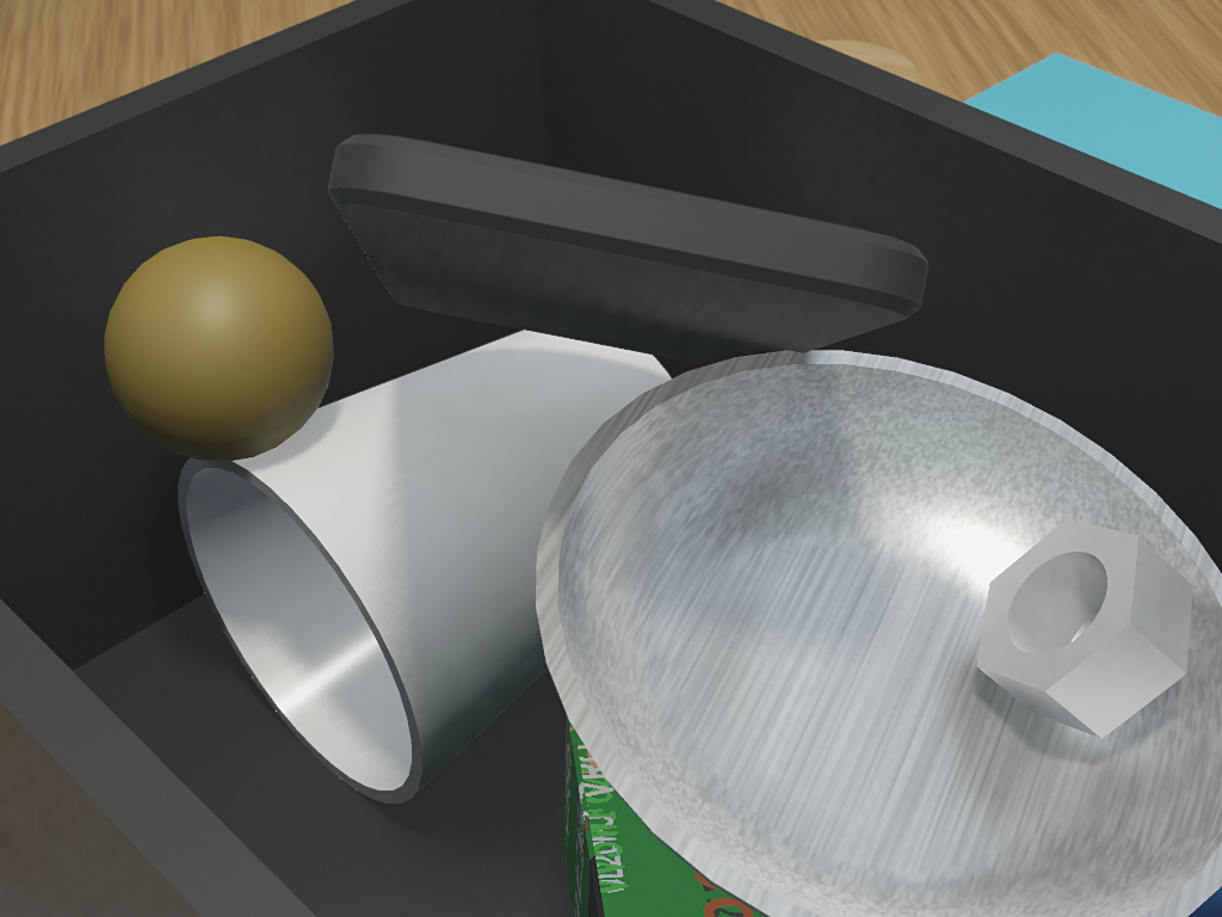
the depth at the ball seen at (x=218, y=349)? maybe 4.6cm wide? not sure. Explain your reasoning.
True size ~ 3.9 cm
Edges: (105, 349), (333, 349)
Size in pixels = 333 - 105 = 228 px
Focal length ~ 1820 px
Depth = focal length * true size / size in pixels = 1820 * 3.9 / 228 = 31.1 cm
